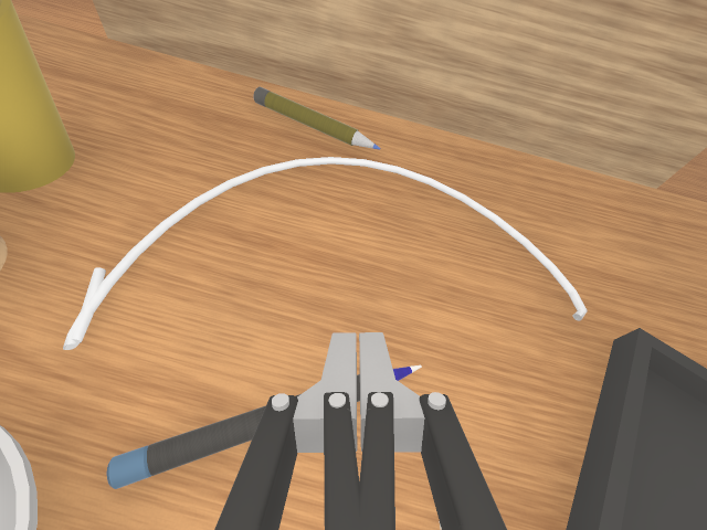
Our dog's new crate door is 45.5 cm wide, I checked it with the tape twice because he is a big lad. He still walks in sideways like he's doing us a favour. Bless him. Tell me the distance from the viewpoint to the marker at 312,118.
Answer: 24.3 cm
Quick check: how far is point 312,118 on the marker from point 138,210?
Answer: 12.9 cm
